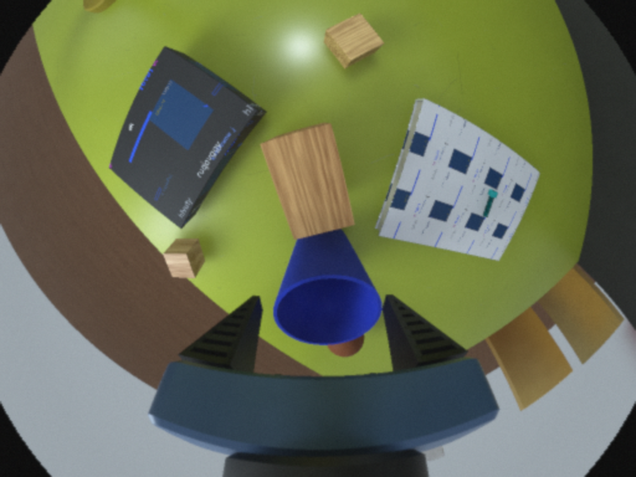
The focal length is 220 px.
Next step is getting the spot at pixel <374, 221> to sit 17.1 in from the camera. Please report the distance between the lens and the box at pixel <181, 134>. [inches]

5.8 in.

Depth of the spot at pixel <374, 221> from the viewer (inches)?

9.4 in.

